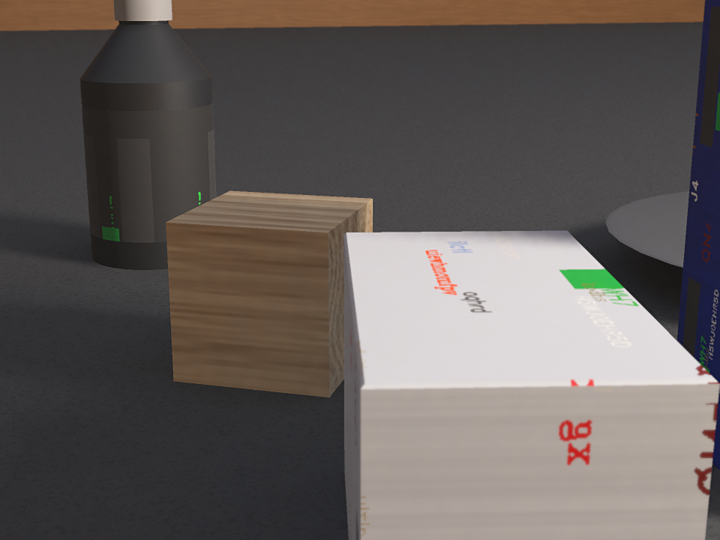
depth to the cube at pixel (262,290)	15.4 inches.
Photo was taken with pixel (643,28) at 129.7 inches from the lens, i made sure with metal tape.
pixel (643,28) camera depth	129.7 inches.
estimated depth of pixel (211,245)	15.5 inches.
